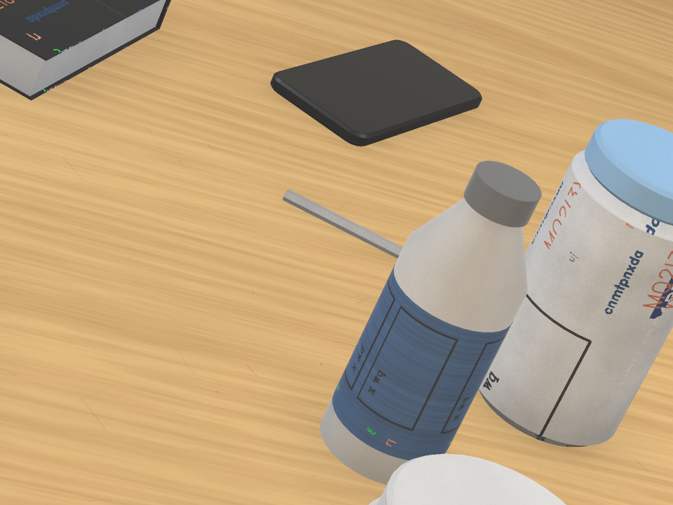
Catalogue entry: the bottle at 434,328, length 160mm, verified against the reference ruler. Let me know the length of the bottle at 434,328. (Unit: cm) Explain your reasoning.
True size ≈ 16.0 cm (given)
No estimate is needed, so the answer is 16.0 cm.
